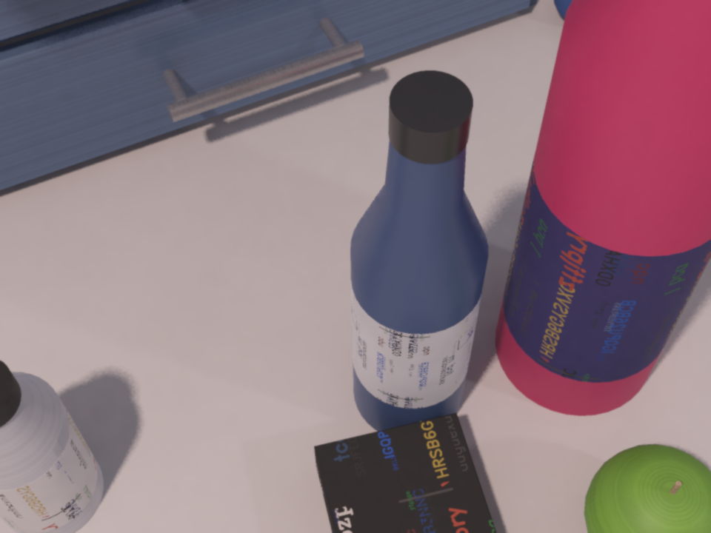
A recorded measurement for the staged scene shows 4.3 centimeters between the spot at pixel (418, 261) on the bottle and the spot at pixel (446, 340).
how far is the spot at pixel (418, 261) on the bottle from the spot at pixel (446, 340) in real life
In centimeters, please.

4.3 centimeters

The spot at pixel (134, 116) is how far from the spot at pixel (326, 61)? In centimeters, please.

9.1 centimeters

